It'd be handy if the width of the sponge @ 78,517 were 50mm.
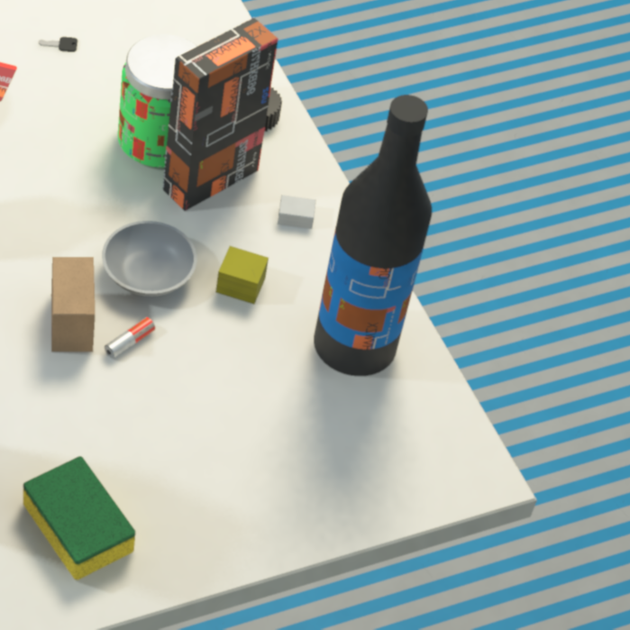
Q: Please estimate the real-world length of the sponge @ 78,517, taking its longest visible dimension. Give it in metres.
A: 0.09 m.
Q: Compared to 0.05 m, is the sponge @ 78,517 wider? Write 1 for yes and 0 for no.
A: 1
